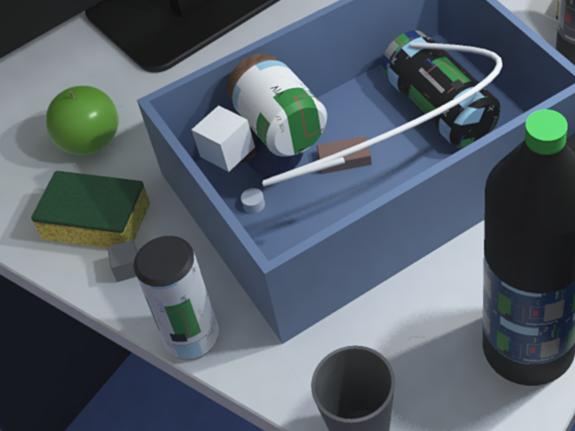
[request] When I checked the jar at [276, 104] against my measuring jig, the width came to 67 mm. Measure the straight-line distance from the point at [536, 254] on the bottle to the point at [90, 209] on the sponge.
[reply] 498 mm
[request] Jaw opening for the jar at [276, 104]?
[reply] 67 mm
